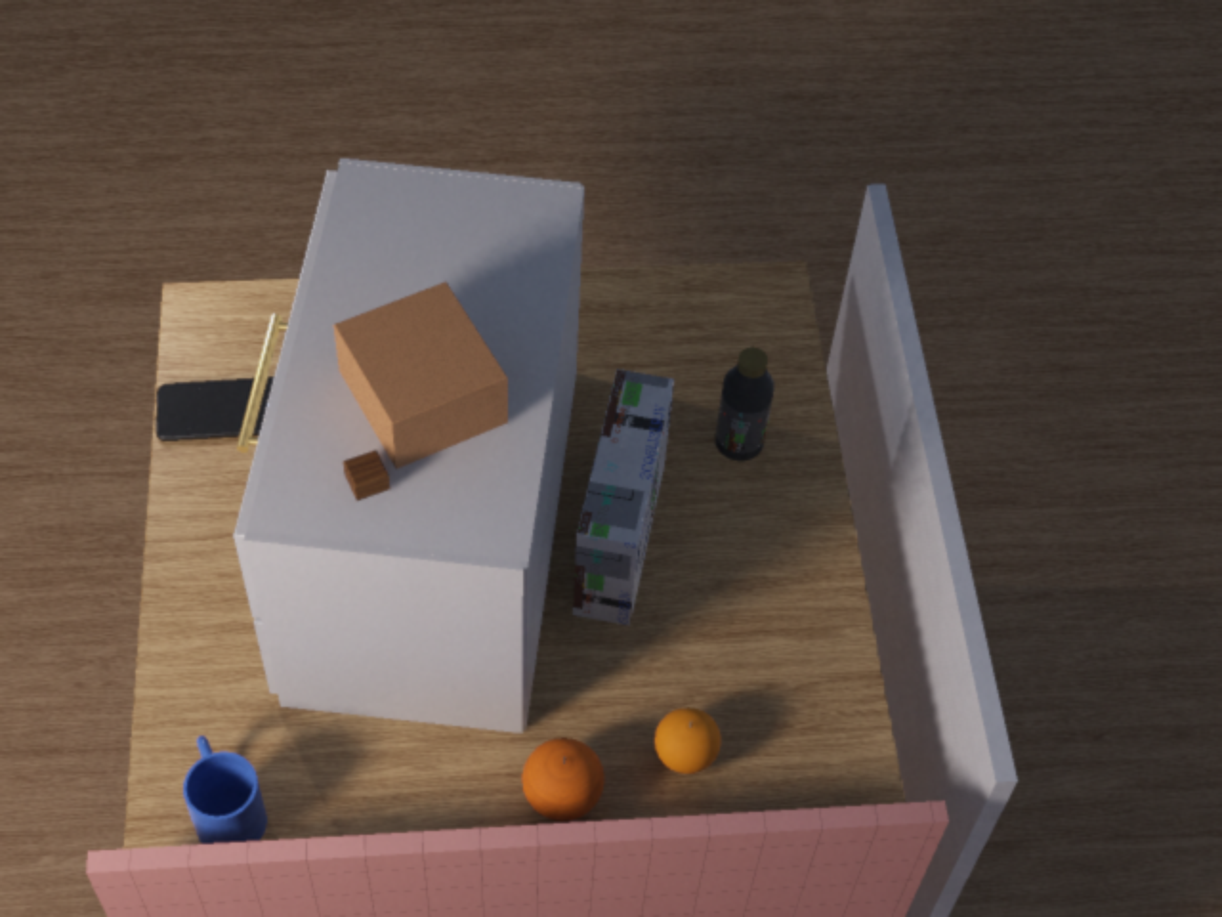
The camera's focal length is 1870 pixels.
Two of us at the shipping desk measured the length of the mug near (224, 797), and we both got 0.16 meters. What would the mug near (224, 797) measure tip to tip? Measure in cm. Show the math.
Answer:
Physical size = 16.0 cm (as stated)
There's nothing to calculate: the length is 16.0 cm.
